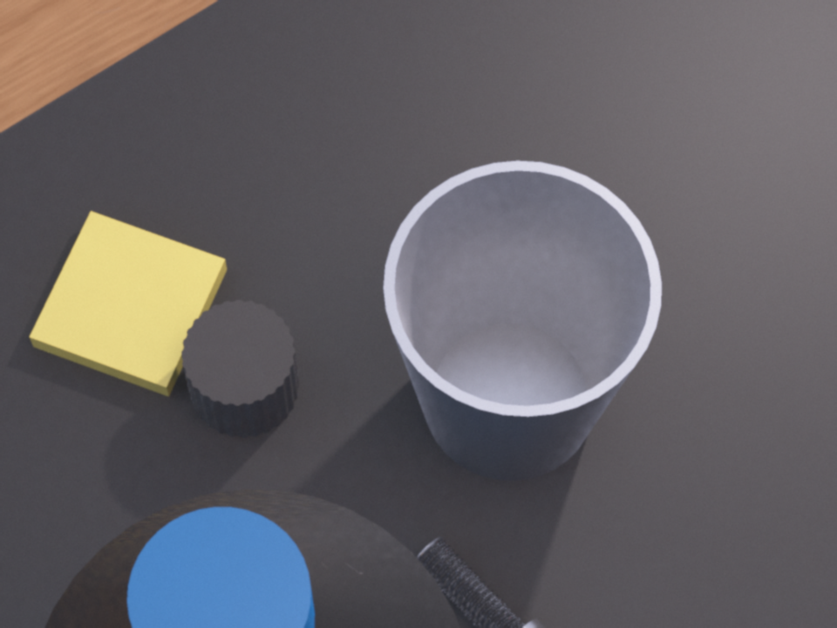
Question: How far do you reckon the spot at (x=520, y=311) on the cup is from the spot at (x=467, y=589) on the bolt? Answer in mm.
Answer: 93 millimetres

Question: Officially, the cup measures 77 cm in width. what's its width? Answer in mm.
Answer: Roughly 77 millimetres. The 77 cm figure must have the wrong number or unit.

